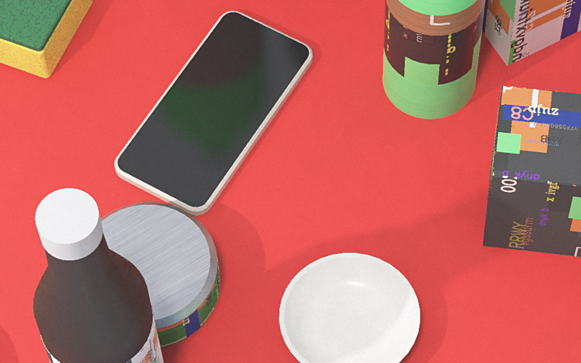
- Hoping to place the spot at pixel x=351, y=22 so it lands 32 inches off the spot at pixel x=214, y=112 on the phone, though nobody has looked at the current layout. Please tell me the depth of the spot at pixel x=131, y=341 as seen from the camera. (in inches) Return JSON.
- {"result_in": 37.1}
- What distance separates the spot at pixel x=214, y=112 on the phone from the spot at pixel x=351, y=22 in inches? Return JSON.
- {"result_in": 4.5}
